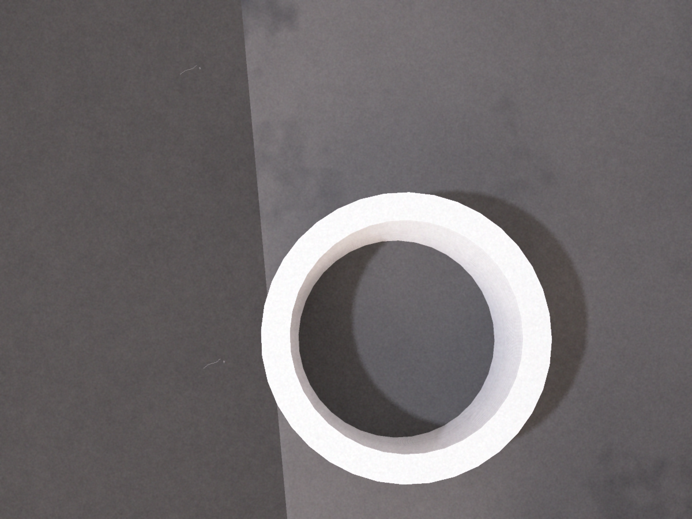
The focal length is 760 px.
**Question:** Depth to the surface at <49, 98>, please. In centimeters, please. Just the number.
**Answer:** 94.9

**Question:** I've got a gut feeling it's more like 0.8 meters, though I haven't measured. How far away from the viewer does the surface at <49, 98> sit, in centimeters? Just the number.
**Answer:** 94.9

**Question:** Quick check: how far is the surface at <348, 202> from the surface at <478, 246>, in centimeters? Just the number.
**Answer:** 6.8

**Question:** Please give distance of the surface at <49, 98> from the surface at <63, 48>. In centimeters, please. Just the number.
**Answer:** 6.6

